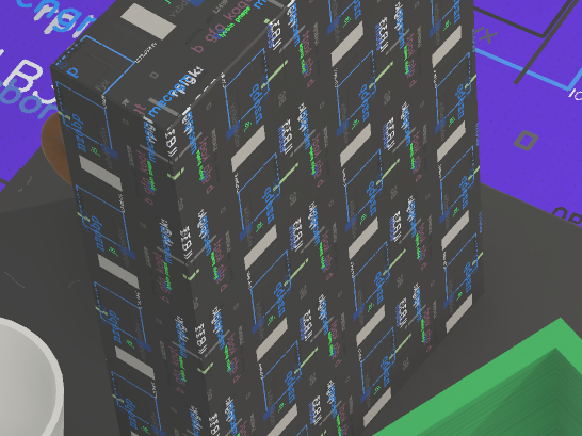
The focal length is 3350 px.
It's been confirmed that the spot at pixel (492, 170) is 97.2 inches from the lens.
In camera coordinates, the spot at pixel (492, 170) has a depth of 97.2 inches.
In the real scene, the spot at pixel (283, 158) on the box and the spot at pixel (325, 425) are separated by 6.9 inches, point to point.
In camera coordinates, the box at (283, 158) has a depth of 45.7 inches.
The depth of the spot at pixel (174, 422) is 48.6 inches.
